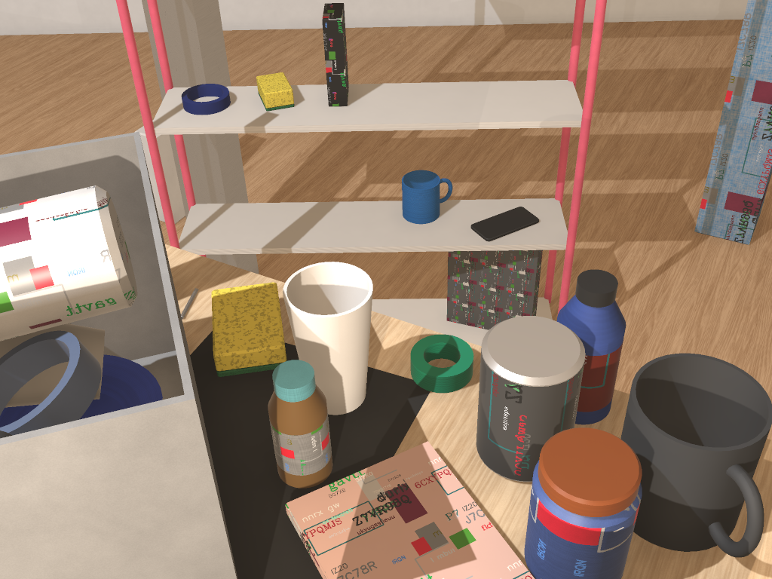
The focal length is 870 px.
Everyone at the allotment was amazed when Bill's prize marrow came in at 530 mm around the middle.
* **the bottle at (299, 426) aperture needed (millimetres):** 42
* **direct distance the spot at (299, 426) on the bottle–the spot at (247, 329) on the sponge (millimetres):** 173
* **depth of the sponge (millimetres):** 772
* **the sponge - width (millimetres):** 62
